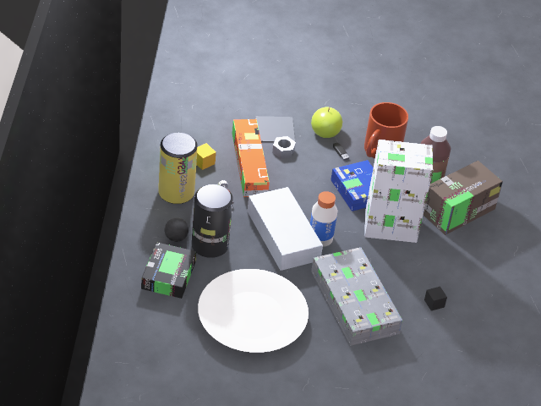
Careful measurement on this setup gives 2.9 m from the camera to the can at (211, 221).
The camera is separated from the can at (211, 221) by 2.9 m.
